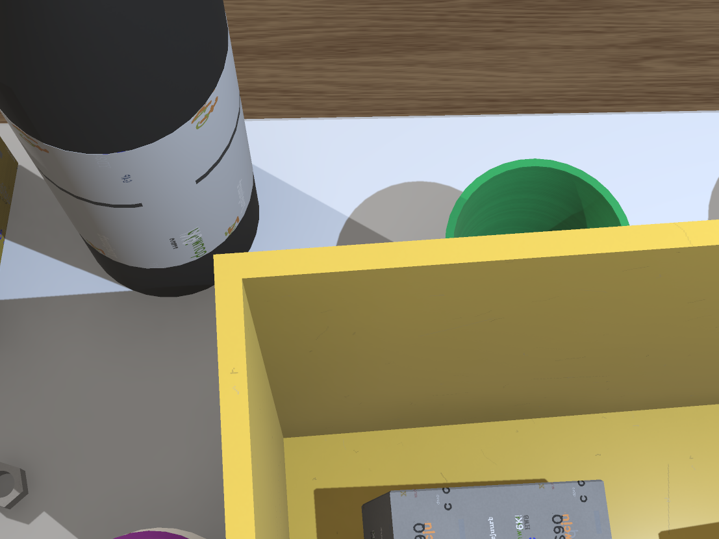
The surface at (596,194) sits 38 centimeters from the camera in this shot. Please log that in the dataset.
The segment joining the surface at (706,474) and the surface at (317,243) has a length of 18 centimeters.
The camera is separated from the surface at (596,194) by 38 centimeters.
